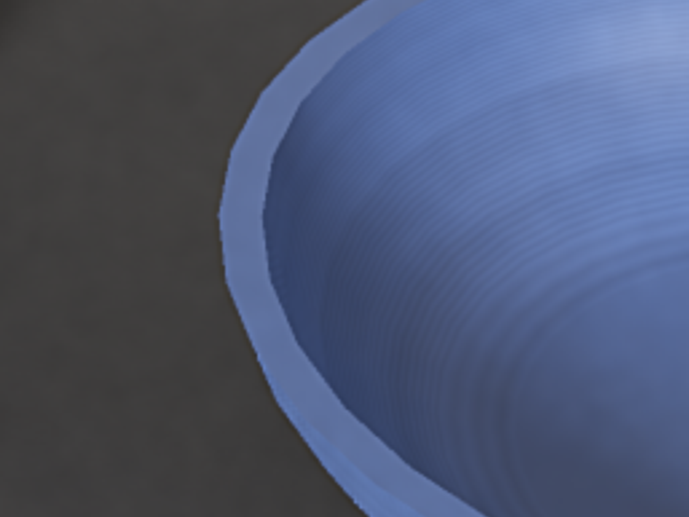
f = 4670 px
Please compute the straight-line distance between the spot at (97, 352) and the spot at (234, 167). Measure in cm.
2.5 cm
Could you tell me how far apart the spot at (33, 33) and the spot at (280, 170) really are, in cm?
5.6 cm
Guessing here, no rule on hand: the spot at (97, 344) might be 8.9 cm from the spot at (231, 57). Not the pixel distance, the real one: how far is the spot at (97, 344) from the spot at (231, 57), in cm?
4.1 cm
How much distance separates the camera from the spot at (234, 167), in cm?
33.1 cm
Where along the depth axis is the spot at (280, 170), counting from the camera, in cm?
33.3 cm
